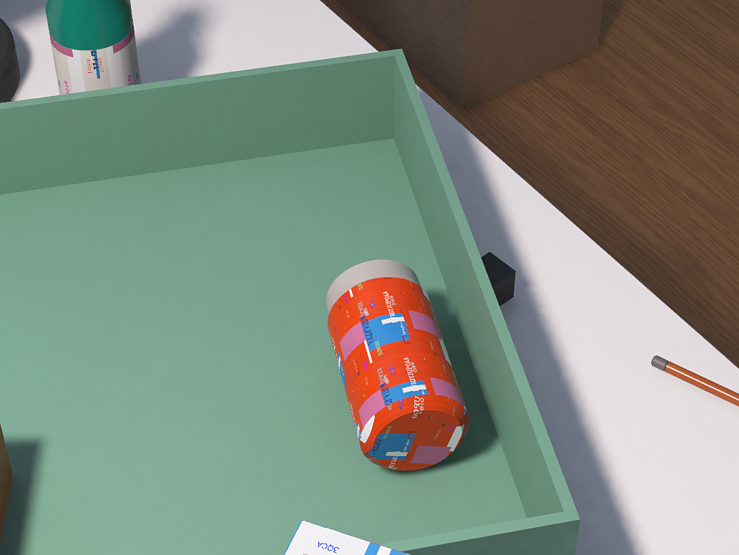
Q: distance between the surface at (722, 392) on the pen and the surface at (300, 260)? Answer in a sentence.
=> A string stretched from the surface at (722, 392) on the pen to the surface at (300, 260) would measure 280 mm.
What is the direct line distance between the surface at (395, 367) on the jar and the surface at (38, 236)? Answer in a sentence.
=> The segment joining the surface at (395, 367) on the jar and the surface at (38, 236) has a length of 296 mm.
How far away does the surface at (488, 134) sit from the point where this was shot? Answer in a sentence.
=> The range from the camera to the surface at (488, 134) is 2137 mm.
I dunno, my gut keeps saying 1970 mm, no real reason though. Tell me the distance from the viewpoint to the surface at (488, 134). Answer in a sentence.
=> In camera coordinates, the surface at (488, 134) has a depth of 2137 mm.
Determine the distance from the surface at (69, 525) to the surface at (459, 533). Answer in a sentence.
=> From the surface at (69, 525) to the surface at (459, 533) it is 232 mm.
